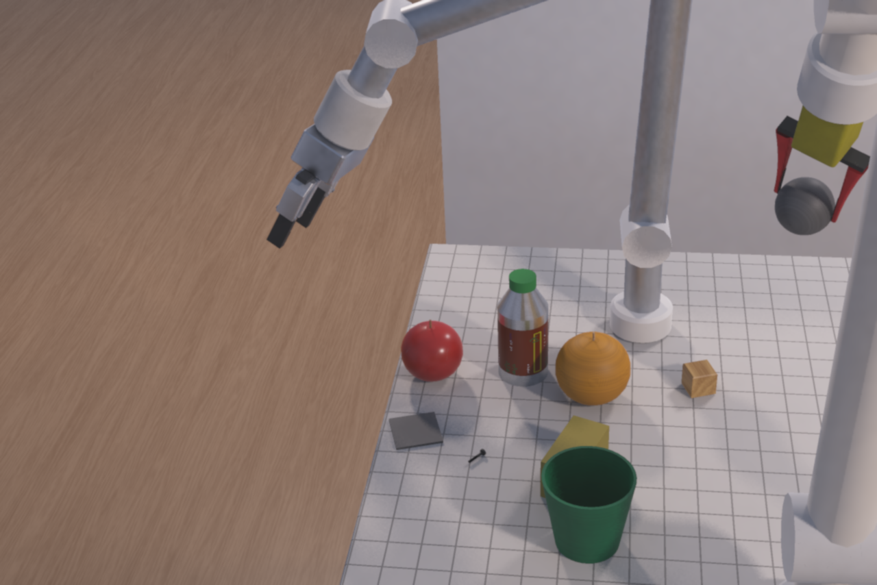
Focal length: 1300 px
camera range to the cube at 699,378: 1.4 m
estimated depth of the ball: 1.2 m
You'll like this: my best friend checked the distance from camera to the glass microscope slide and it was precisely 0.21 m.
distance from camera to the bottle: 1.4 m
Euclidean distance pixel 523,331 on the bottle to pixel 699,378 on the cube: 0.2 m
